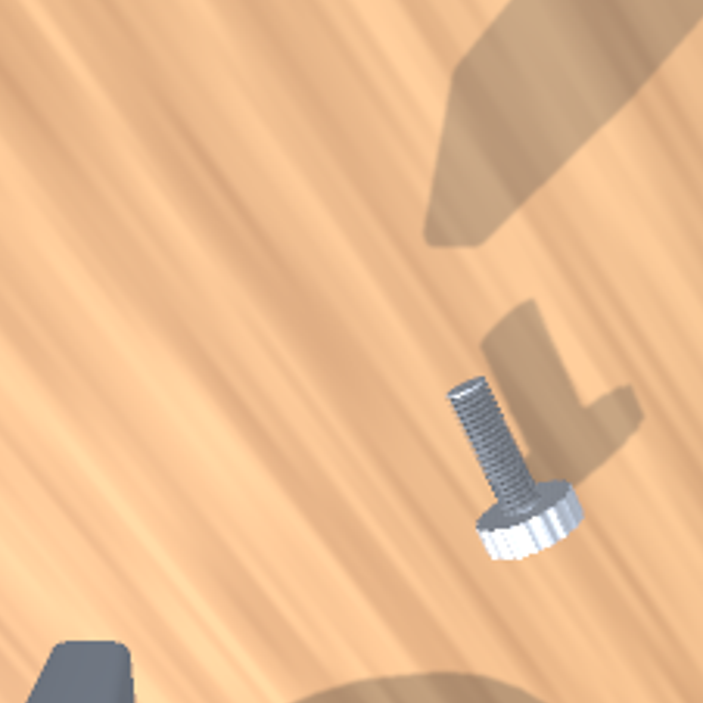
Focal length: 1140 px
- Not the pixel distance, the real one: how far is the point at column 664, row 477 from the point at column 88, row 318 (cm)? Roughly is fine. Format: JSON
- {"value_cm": 9}
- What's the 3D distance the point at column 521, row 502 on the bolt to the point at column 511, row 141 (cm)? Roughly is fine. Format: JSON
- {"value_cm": 5}
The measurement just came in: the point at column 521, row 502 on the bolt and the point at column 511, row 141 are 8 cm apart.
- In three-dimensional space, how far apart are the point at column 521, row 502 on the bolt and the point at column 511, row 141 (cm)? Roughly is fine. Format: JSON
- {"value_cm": 8}
